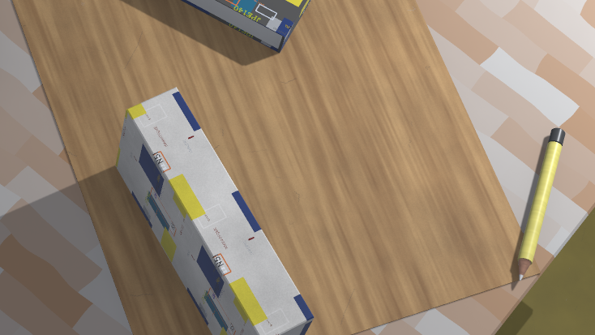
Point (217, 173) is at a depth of 1103 millimetres.
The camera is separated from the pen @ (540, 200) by 1225 millimetres.
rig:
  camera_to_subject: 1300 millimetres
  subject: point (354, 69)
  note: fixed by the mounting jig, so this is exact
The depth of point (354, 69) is 1300 millimetres.
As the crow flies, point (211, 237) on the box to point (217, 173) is 45 millimetres.
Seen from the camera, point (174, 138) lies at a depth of 1148 millimetres.
